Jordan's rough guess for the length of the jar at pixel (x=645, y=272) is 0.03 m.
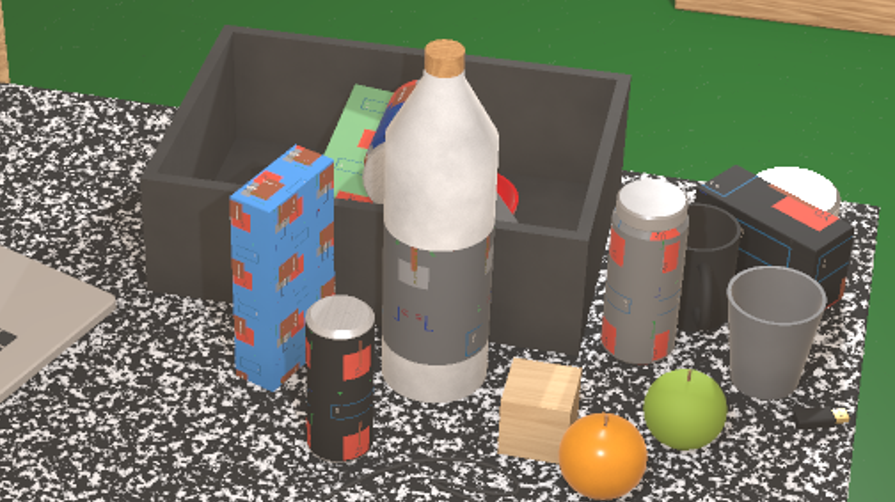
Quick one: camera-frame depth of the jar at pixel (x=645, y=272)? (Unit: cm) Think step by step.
Actual size ~ 15.9 cm
Edge pixels: (636, 364), (654, 180)
Size in pixels = sqrt((654 - 636)**2 + (364 - 180)**2) = 185 px
Focal length ~ 2210 px
Depth = focal length * actual size / size in pixels = 2210 * 15.9 / 185 = 189.9 cm
